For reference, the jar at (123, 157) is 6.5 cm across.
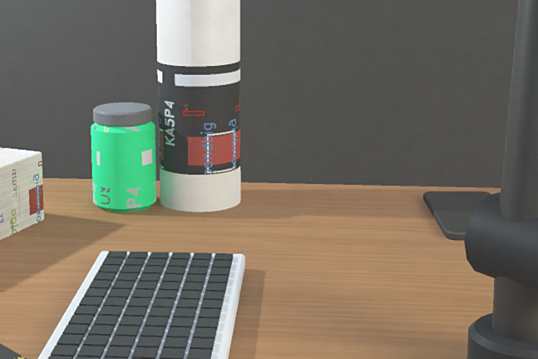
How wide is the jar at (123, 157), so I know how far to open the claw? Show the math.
Real size ≈ 6.5 cm (as stated)
Answer: 6.5 cm
